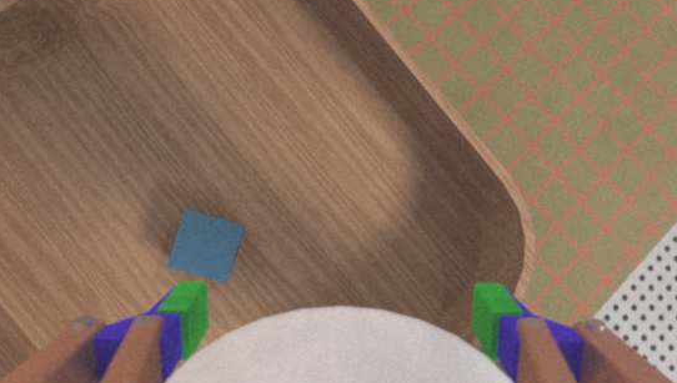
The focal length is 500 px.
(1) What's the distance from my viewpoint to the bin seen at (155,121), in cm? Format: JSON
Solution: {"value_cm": 32}
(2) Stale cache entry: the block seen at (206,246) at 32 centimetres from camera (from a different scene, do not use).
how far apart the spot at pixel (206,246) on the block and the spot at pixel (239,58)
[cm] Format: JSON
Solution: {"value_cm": 12.6}
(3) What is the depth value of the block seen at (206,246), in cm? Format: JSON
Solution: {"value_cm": 29.6}
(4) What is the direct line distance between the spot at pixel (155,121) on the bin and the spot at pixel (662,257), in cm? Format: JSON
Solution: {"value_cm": 136.3}
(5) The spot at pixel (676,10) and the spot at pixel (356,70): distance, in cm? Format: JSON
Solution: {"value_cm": 25.7}
